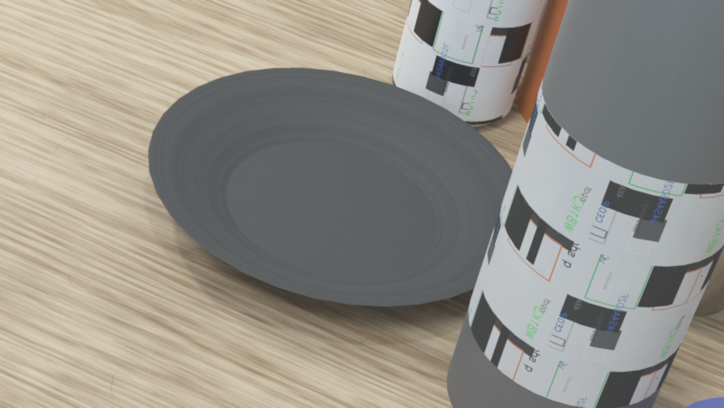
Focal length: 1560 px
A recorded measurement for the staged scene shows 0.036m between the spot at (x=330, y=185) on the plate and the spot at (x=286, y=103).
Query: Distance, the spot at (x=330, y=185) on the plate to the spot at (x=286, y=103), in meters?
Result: 0.036m
